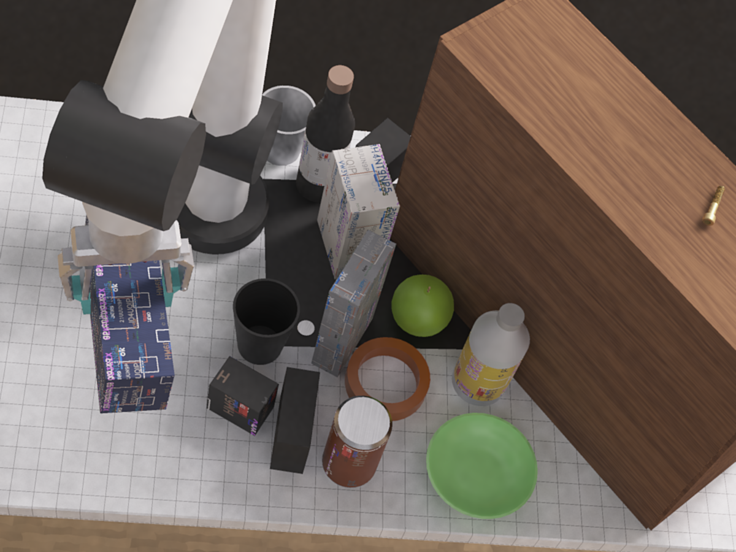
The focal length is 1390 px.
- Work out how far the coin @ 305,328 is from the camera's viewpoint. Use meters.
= 1.74
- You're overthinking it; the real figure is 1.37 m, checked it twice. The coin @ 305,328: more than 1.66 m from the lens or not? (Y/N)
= N.
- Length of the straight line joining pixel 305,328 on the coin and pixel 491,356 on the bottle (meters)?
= 0.2
